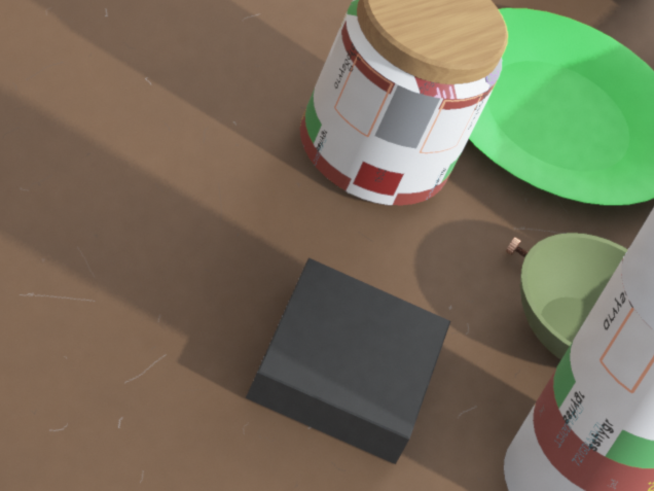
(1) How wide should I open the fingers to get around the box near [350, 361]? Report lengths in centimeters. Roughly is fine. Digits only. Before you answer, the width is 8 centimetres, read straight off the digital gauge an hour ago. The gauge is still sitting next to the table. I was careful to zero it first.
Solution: 8
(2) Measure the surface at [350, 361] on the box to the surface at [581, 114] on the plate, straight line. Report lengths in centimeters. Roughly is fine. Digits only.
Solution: 29
